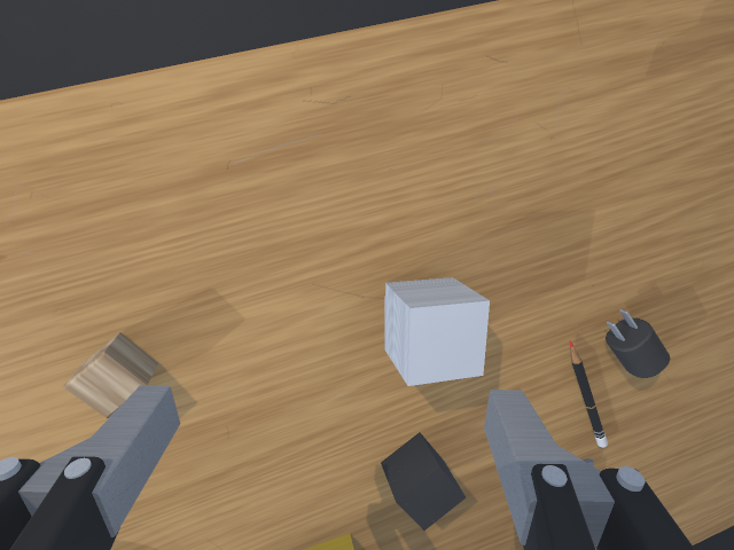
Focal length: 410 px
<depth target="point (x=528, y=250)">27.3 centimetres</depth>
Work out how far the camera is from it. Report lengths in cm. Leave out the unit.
27.3
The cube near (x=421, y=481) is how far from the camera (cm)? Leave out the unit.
25.9
